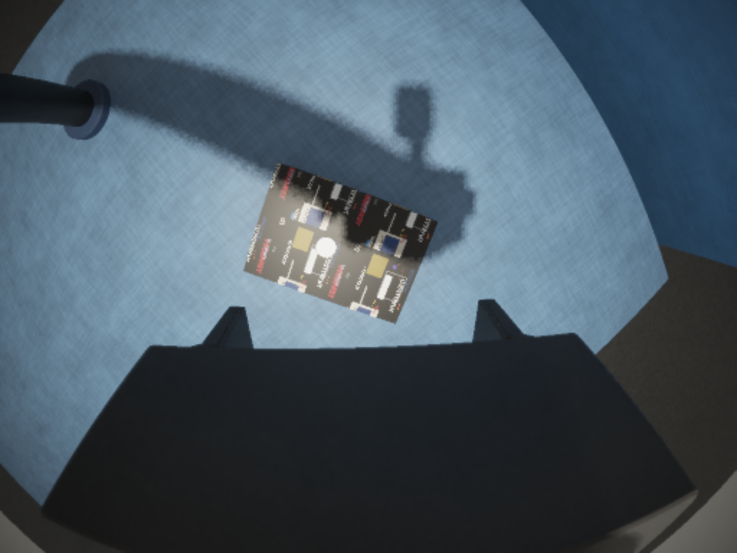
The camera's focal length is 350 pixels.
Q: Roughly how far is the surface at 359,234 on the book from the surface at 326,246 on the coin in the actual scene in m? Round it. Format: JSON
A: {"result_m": 0.04}
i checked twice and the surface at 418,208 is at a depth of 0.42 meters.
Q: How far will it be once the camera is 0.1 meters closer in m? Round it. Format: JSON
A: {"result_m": 0.32}
